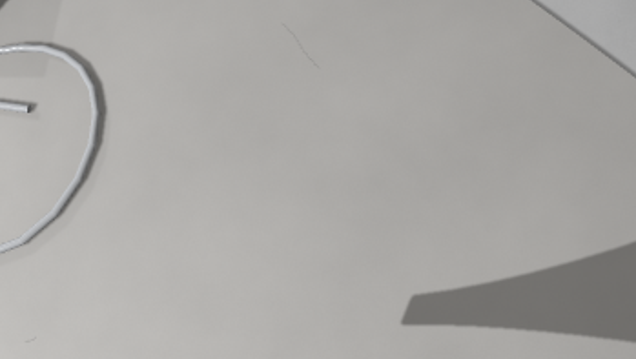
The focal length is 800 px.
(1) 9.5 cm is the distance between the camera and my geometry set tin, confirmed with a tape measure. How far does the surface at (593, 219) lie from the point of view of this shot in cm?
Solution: approximately 26.8 cm
